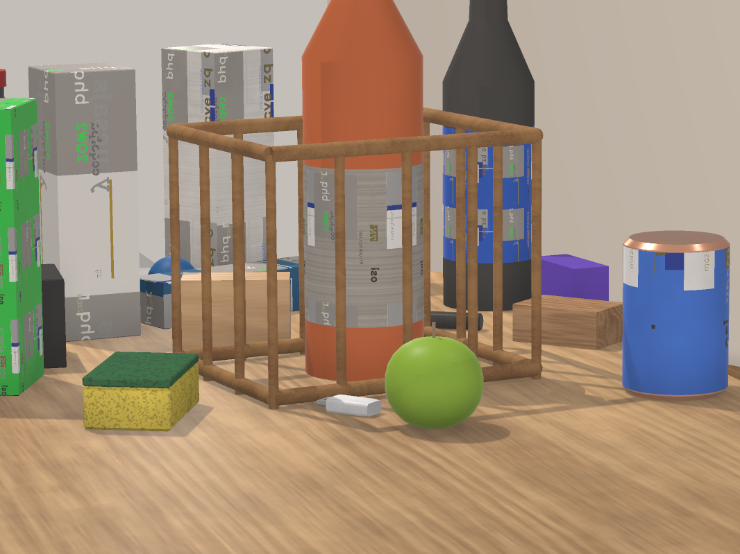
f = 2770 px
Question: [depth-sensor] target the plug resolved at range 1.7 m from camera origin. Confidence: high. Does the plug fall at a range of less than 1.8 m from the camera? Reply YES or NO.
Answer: YES

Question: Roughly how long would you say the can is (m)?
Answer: 0.1 m

